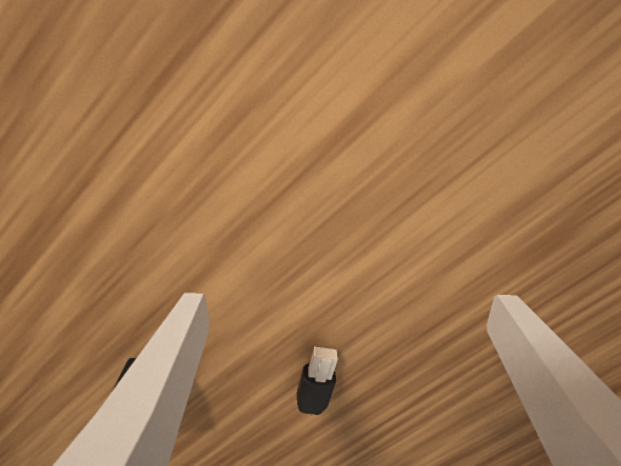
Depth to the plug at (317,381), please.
207 millimeters
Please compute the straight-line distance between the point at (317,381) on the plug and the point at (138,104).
151 millimeters
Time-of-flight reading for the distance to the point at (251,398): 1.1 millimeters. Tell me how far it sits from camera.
1.1 millimeters can't be right. It looks like about 230 millimeters.
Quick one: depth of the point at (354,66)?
150 millimeters
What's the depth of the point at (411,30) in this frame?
145 millimeters
